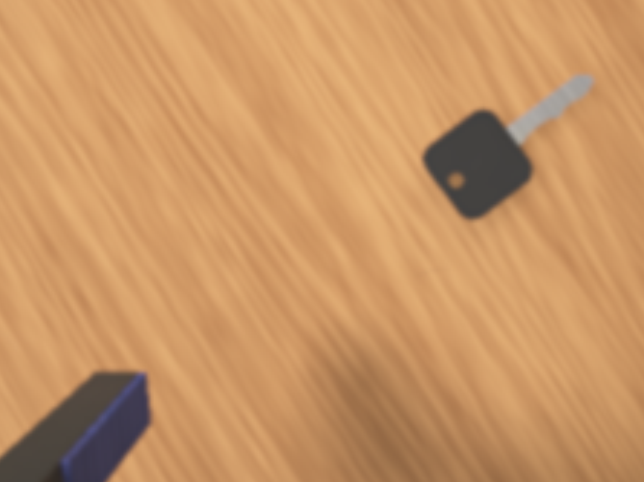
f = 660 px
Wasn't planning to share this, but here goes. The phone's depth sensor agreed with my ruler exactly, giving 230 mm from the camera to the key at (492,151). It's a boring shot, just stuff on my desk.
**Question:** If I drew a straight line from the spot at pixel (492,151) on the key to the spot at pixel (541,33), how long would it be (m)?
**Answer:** about 0.048 m

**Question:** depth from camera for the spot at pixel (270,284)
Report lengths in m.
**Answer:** about 0.255 m

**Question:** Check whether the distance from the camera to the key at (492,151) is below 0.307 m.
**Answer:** yes

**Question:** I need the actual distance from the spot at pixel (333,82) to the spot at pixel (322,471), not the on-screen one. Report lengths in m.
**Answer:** about 0.141 m

